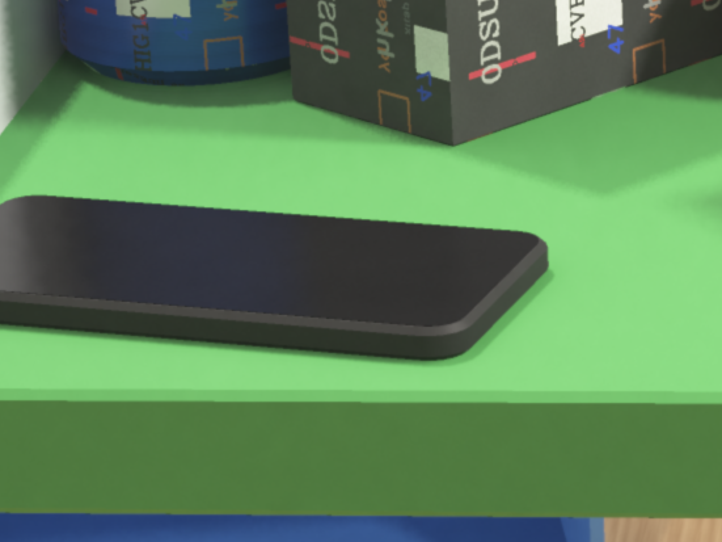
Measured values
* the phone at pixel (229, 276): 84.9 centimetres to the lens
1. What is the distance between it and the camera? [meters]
According to the information above, 0.849 metres.
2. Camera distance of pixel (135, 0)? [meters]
The depth is 0.974 metres.
